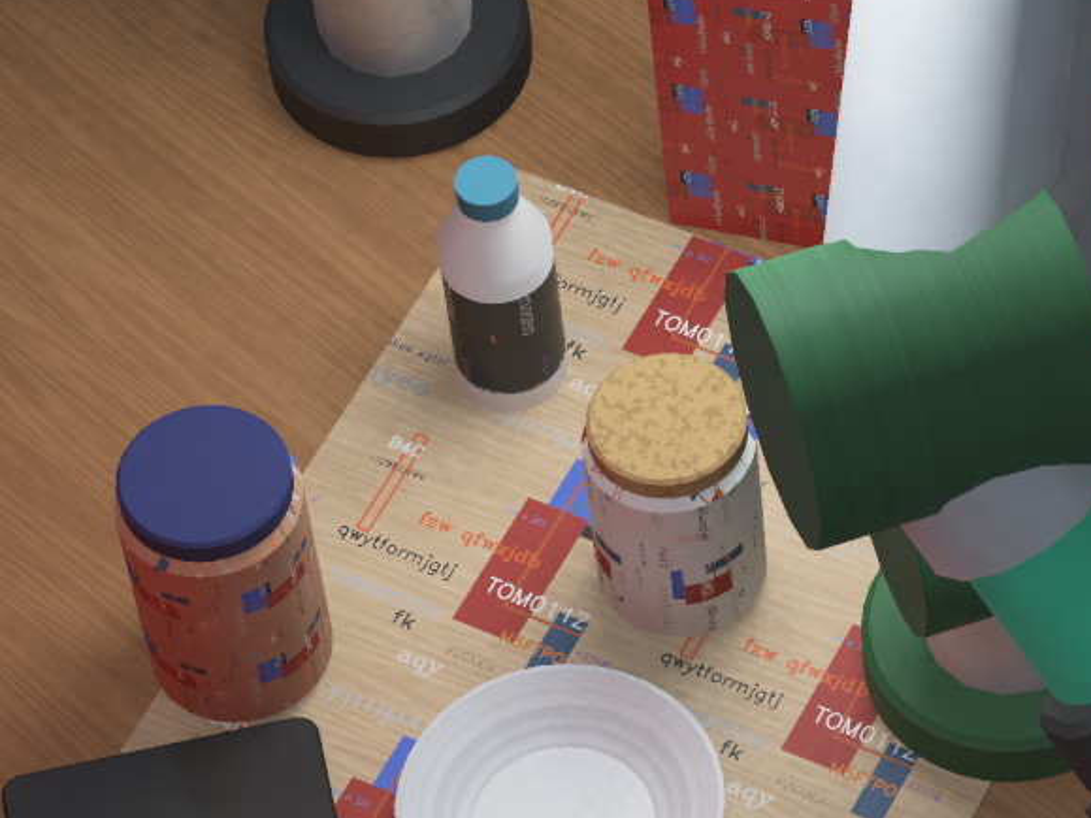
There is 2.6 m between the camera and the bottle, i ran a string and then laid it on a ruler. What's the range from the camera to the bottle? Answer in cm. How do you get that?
Distance from the camera = 260.0 cm (your figure)
There's nothing to calculate: the depth is 260.0 cm.
